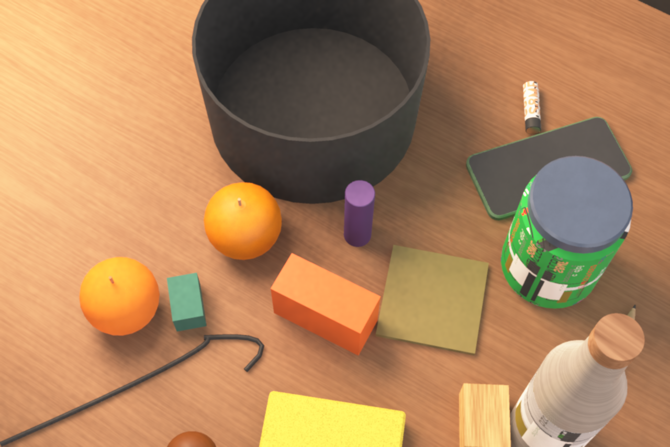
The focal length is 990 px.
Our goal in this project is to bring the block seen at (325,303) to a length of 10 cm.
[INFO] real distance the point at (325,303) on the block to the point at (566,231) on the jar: 19.6 cm
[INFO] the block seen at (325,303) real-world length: 8.8 cm
